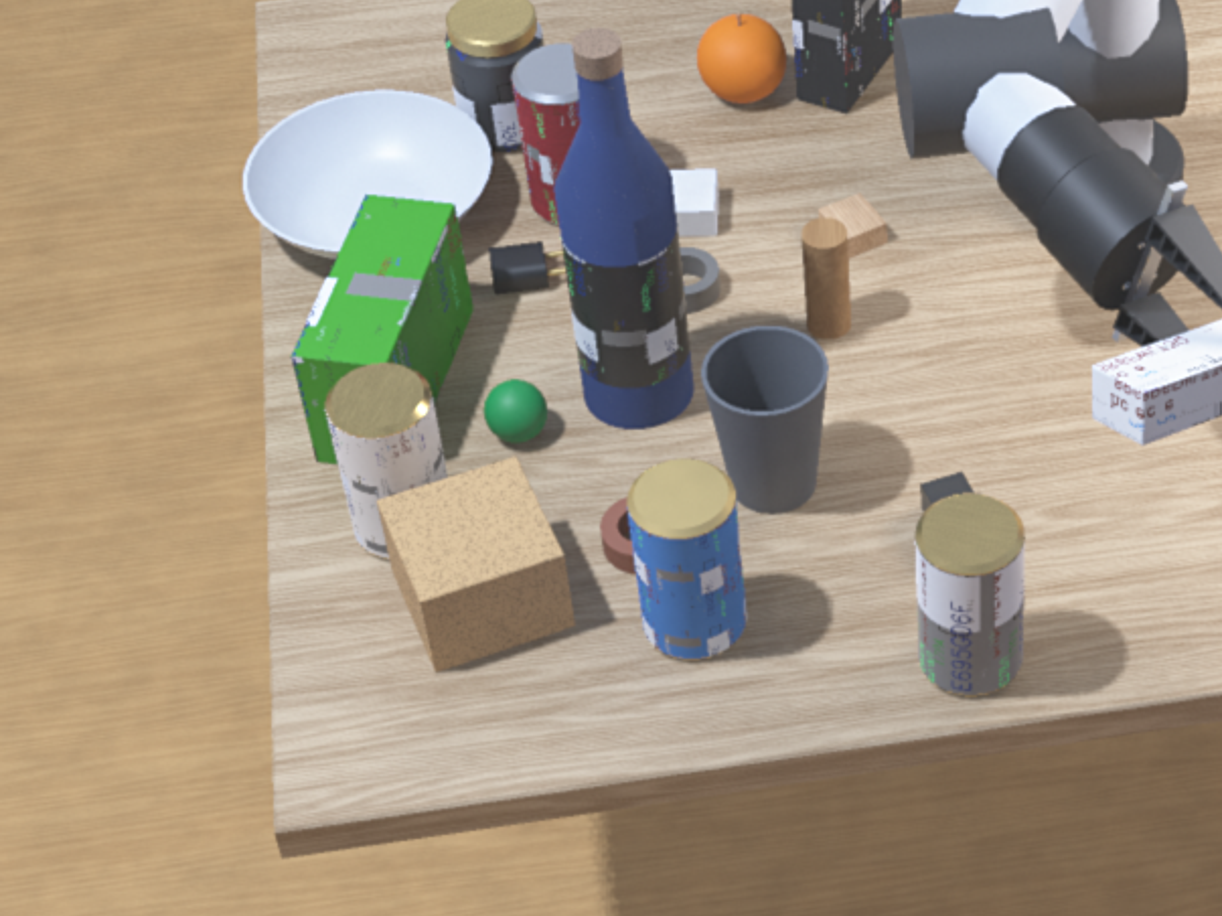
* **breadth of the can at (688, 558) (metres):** 0.07
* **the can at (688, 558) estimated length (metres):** 0.13
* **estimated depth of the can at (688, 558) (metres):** 1.78
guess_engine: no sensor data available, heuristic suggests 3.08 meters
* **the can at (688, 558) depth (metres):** 1.78
